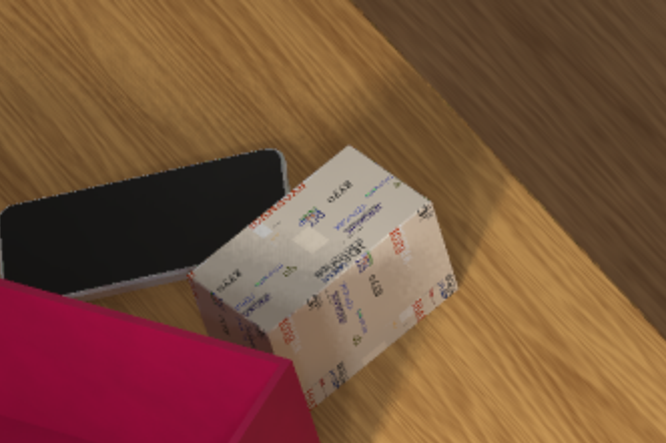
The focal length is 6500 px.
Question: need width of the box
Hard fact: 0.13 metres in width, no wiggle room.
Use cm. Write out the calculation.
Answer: True span ≈ 13.0 cm (from the question)
Answer: 13.0 cm
